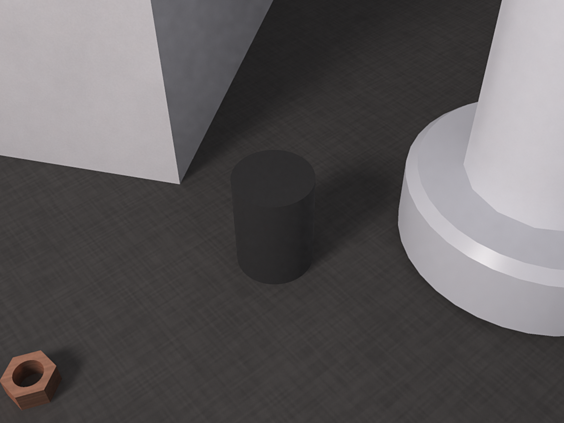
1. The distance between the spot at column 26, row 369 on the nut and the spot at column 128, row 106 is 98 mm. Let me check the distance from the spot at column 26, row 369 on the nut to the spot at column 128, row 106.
98 mm
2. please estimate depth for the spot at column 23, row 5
The depth is 229 mm.
